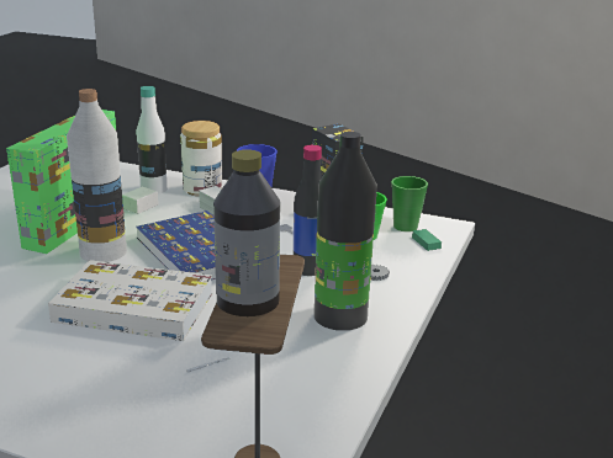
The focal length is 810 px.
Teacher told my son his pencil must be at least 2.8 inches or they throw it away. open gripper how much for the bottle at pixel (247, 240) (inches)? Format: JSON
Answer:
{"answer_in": 2.6}
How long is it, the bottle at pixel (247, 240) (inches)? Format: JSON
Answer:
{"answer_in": 6.9}
